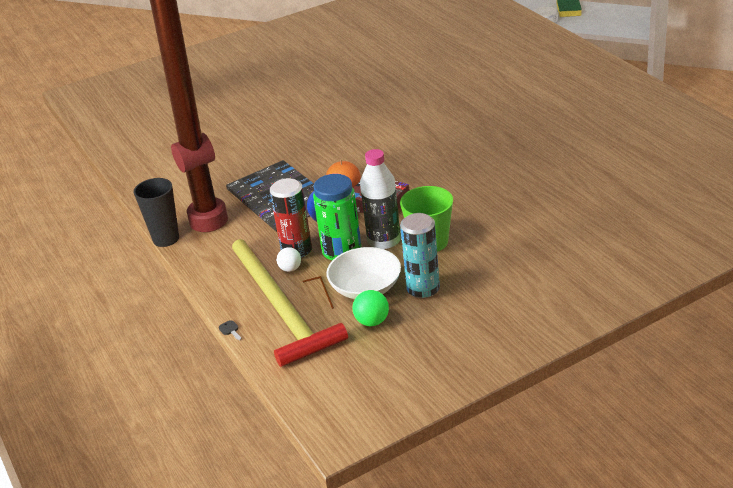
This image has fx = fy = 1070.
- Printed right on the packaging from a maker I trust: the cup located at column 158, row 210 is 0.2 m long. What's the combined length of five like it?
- 1 m
